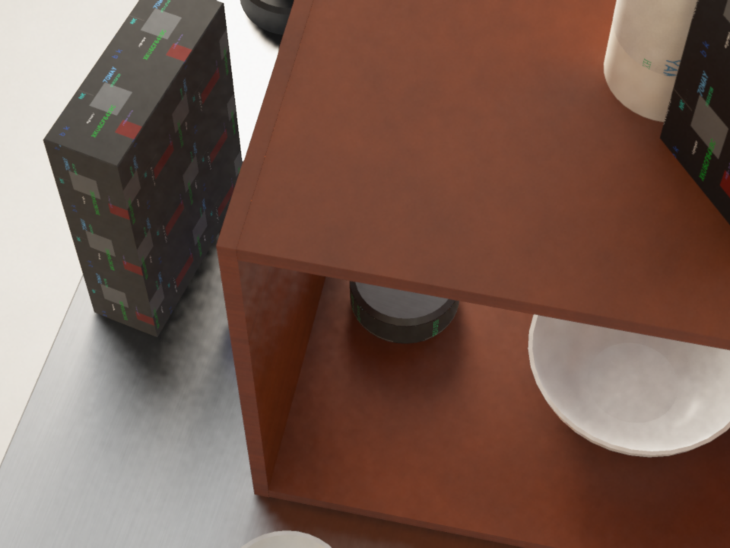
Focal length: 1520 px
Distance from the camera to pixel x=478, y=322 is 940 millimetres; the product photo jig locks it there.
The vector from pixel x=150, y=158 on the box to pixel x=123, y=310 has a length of 137 millimetres.
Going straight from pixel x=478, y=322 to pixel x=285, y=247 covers 299 millimetres.
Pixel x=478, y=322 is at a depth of 940 millimetres.
